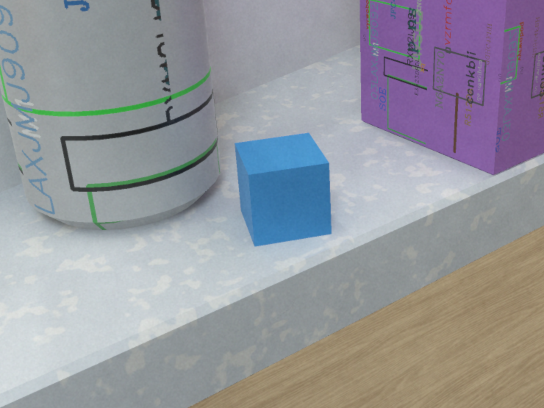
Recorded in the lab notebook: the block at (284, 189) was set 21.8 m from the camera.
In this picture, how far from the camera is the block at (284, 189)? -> 21.8 m can't be right. It looks like about 21.8 centimeters.
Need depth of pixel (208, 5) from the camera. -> 31.2 centimeters
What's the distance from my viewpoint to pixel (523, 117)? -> 25.3 centimeters
